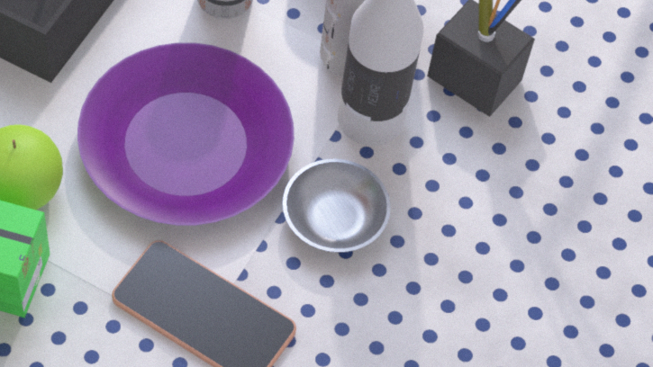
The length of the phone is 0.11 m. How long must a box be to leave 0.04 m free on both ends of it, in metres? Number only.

0.19

